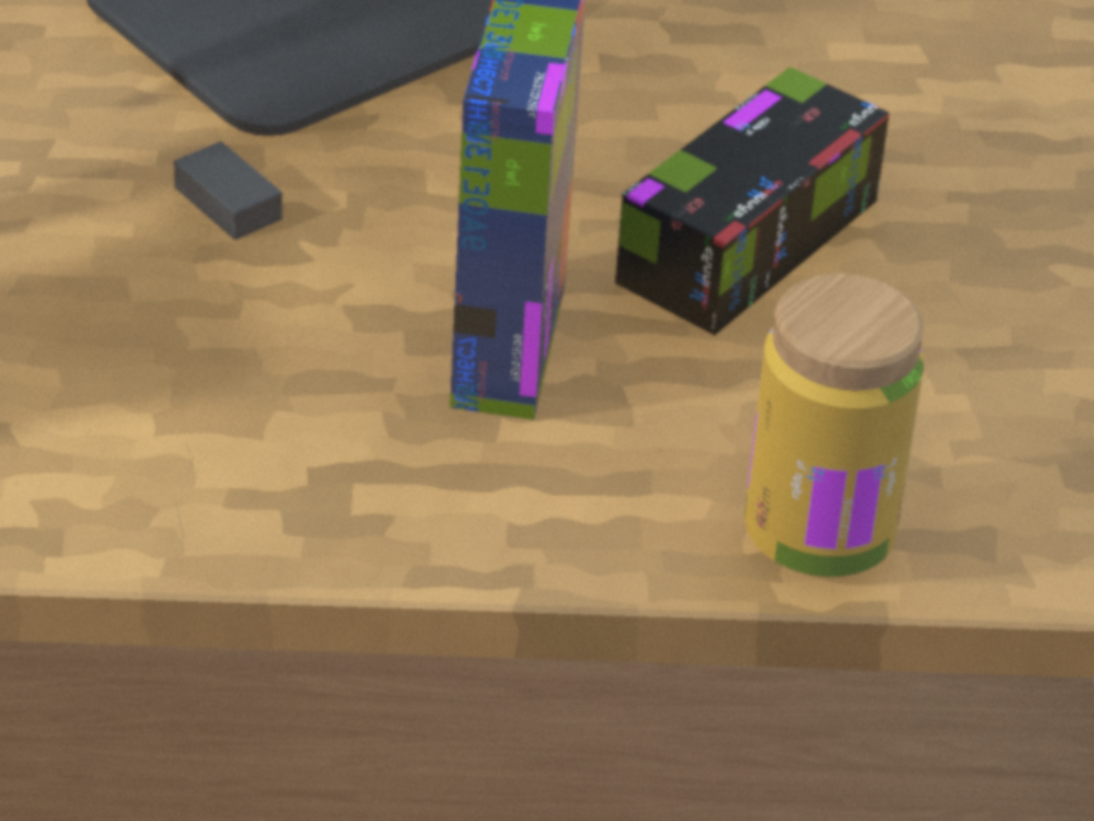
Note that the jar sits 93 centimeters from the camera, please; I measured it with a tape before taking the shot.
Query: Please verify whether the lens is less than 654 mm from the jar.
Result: No.
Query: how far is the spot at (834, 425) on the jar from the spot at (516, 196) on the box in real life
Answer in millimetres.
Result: Straight line: 128 mm.
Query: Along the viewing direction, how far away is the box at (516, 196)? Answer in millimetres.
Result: It's 980 mm away.
